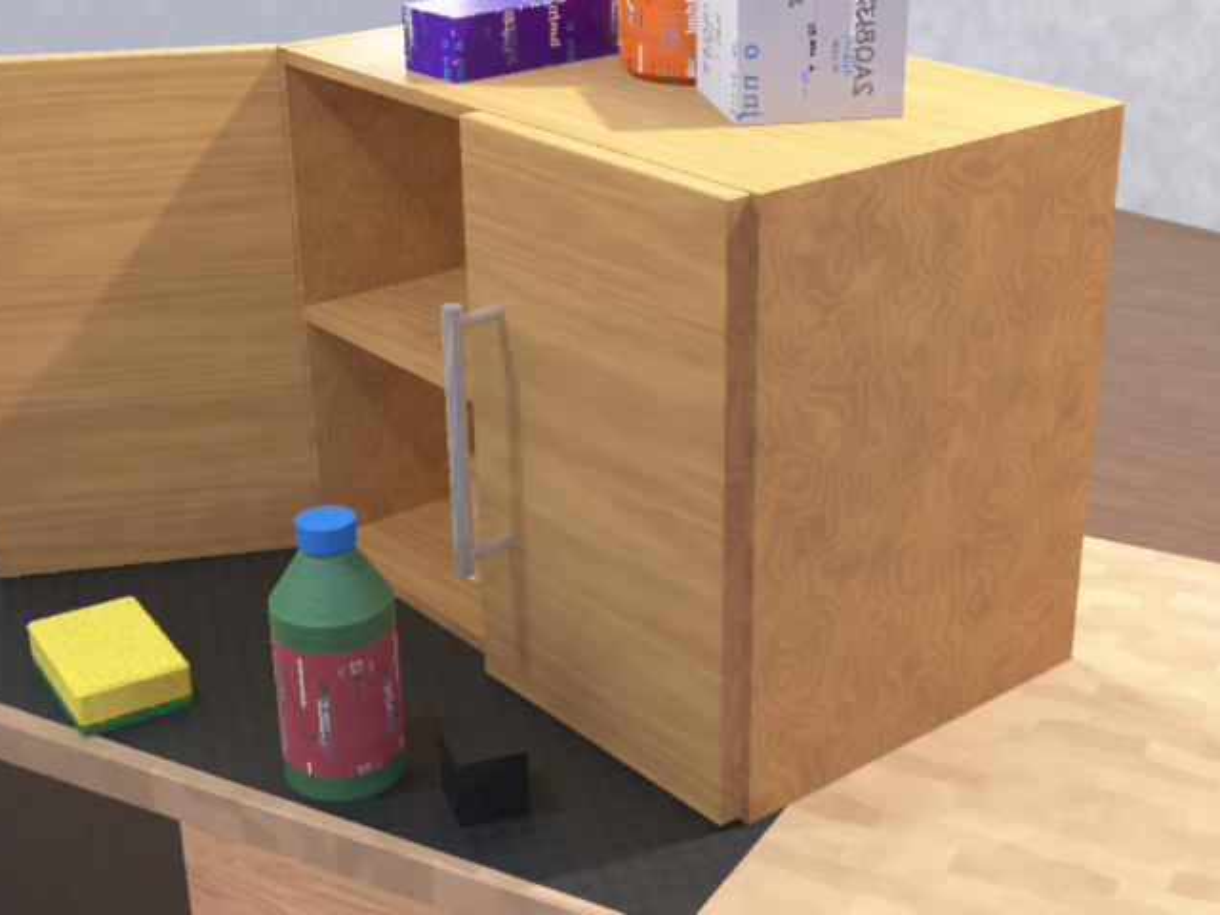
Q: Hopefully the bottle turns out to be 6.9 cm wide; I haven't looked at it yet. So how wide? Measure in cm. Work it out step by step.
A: Depth ≈ 96.7 cm
Opposite edges: (273, 658), (396, 647)
Size in the image = √((396 − 273)² + (658 − 647)²) = 123 px
Focal length ≈ 1900 px
Real size = depth × size in the image / focal length = 96.7 × 123 / 1900 = 6.3 cm
